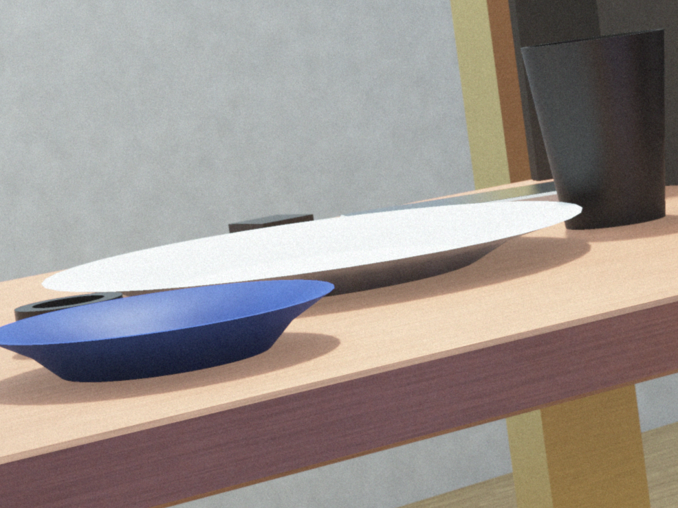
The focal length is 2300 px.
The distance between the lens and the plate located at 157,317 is 96 centimeters.
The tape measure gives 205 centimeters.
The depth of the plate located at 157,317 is 205 centimeters.
